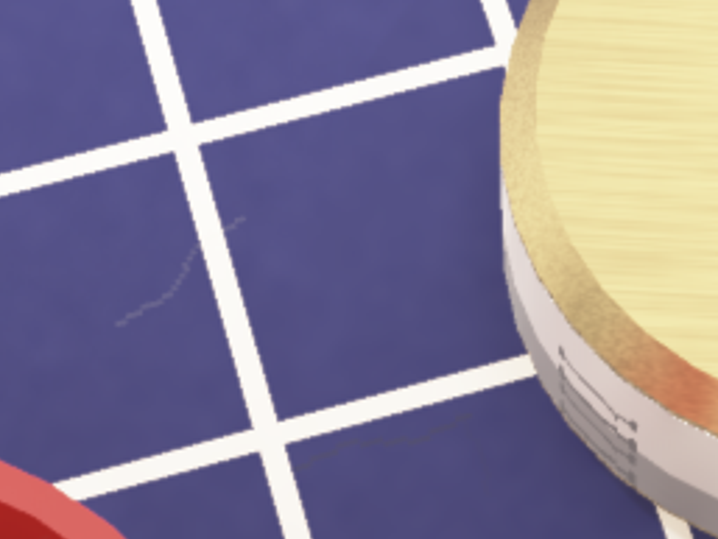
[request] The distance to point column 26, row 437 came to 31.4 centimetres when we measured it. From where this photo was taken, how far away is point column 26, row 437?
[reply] 31.4 centimetres
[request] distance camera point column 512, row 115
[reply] 29.8 centimetres
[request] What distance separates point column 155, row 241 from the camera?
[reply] 32.3 centimetres
